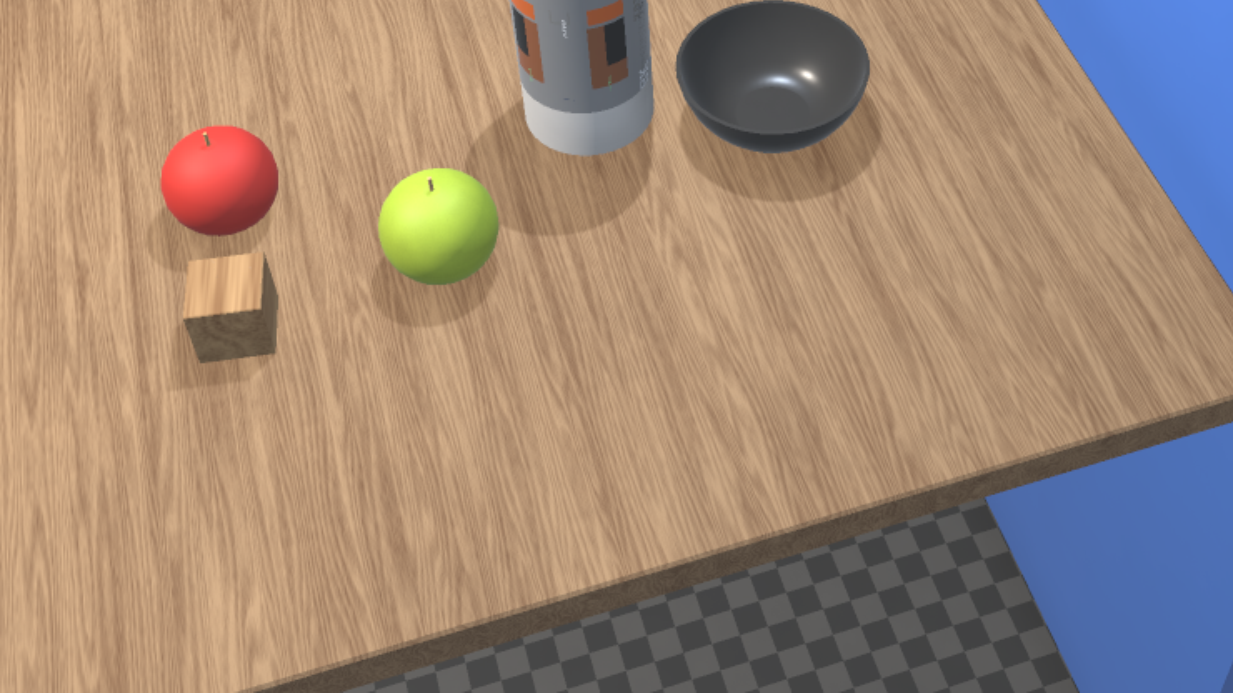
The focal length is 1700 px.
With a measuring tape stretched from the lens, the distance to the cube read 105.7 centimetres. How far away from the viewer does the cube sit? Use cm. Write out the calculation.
Depth = 105.7 cm (as stated)
So the depth is 105.7 cm.
